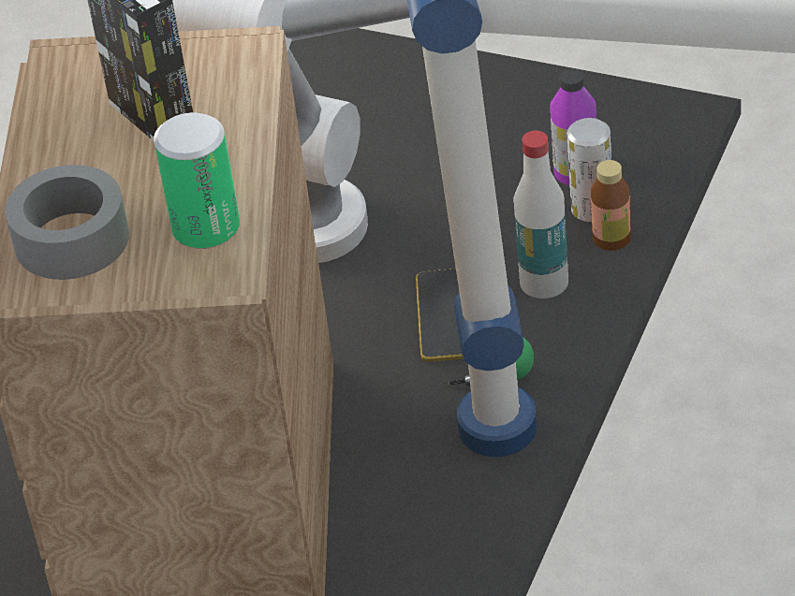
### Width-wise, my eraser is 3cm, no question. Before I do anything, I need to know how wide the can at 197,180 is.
7cm

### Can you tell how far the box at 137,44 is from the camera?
247cm

